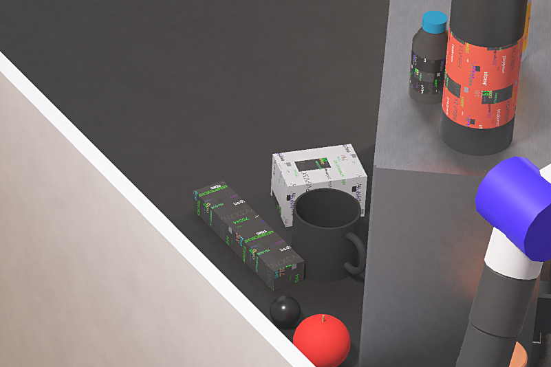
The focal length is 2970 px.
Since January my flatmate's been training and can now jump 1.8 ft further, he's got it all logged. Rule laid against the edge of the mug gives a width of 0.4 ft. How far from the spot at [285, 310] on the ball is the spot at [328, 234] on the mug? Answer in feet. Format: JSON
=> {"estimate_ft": 0.6}
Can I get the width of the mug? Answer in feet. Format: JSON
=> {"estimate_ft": 0.4}
